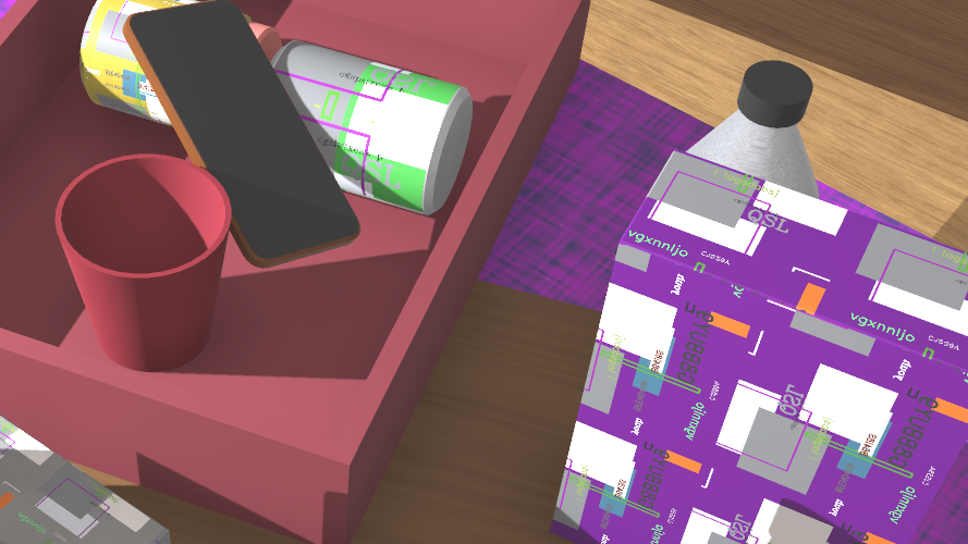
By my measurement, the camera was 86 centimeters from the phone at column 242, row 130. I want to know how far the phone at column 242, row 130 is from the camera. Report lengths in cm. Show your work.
Distance from the camera = 86.0 cm, as given
No estimate is needed, so the answer is 86.0 cm.
